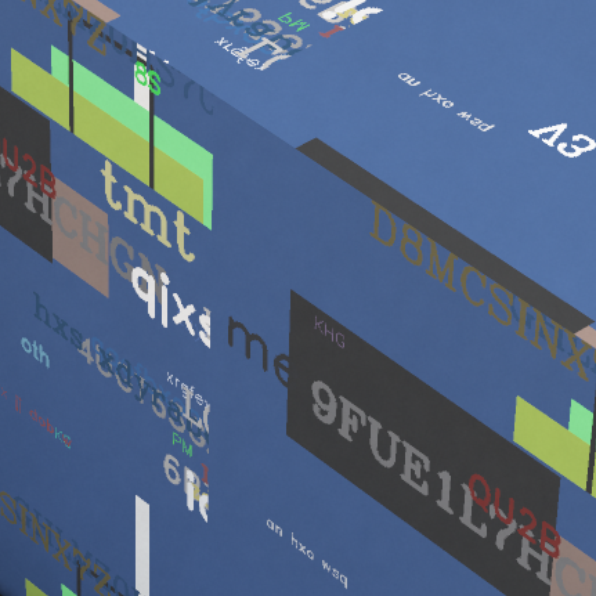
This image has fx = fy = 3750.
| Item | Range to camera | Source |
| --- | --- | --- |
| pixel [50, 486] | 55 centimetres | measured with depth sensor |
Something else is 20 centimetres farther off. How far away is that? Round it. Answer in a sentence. Going by the figure you gave, it's 75 centimetres.
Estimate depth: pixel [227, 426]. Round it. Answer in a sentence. The camera is 51 centimetres from pixel [227, 426].
